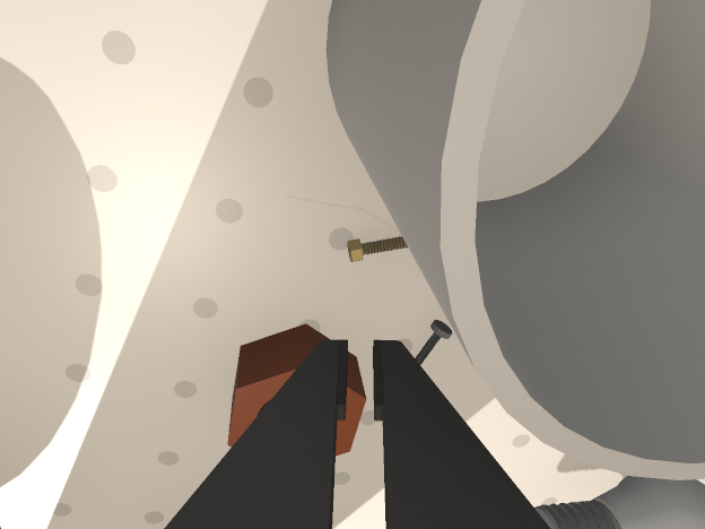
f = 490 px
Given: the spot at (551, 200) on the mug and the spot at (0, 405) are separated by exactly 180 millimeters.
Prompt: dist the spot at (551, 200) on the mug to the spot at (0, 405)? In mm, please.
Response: 180 millimeters

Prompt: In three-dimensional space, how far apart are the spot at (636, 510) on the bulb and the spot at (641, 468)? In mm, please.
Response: 169 millimeters

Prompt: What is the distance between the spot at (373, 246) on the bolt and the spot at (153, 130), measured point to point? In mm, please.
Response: 67 millimeters

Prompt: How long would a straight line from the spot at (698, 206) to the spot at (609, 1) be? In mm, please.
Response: 57 millimeters

